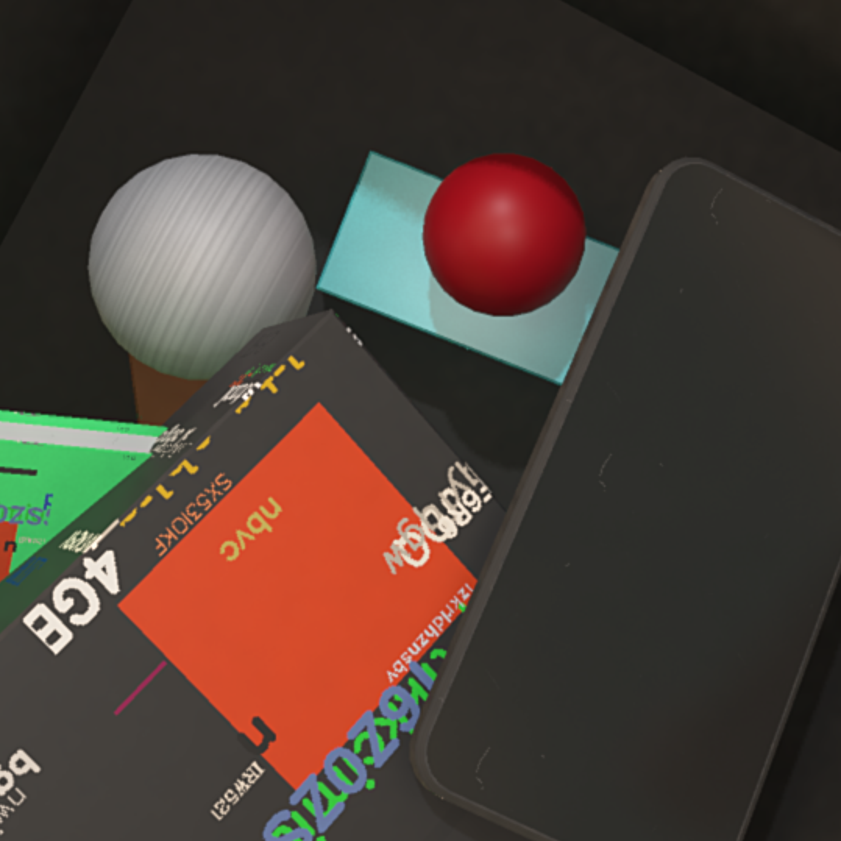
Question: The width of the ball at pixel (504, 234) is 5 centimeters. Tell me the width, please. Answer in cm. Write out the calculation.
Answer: Physical size ≈ 5.0 cm (from the question)
There's nothing to calculate: the width is 5.0 cm.
